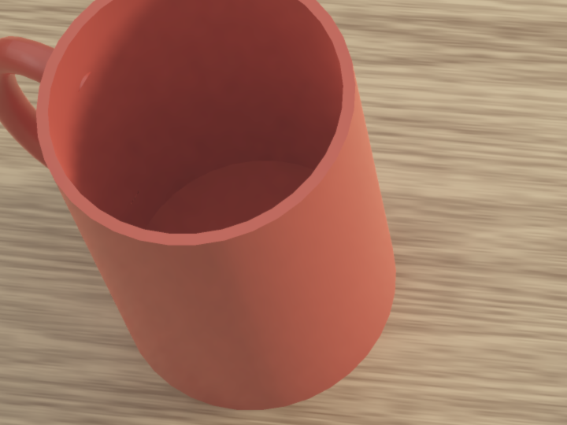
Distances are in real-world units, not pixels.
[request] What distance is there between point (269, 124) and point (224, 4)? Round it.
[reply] about 3 in
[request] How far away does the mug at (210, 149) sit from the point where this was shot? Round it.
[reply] about 27 in
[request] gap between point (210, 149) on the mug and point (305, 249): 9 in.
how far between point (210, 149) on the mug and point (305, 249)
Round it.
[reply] 9 in
